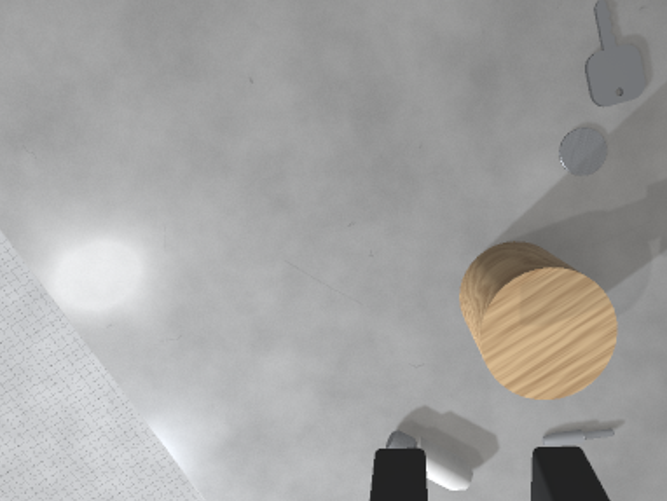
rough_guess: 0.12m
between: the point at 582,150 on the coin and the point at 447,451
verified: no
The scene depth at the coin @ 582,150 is 0.249m.
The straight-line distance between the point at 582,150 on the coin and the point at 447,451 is 0.178m.
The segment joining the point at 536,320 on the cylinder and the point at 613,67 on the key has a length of 0.136m.
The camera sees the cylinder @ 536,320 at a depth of 0.21m.
